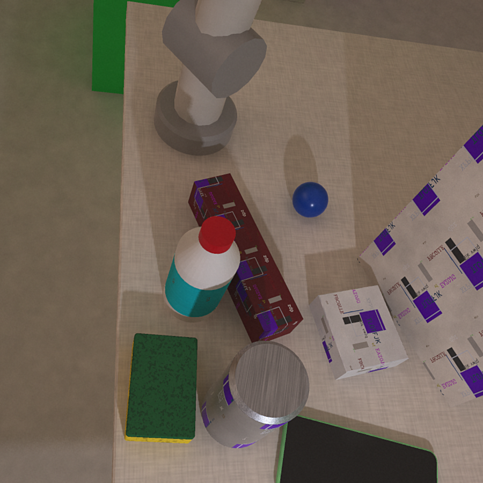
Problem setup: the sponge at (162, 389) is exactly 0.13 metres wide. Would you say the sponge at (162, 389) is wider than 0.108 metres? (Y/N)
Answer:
Y
